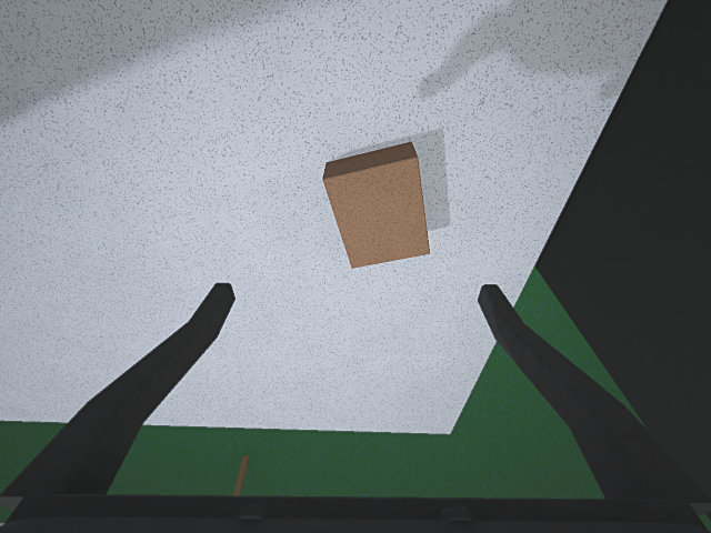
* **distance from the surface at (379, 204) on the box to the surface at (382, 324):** 6.7 inches
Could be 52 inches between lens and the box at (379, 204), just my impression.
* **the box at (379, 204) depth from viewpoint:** 9 inches
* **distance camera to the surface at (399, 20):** 7.4 inches
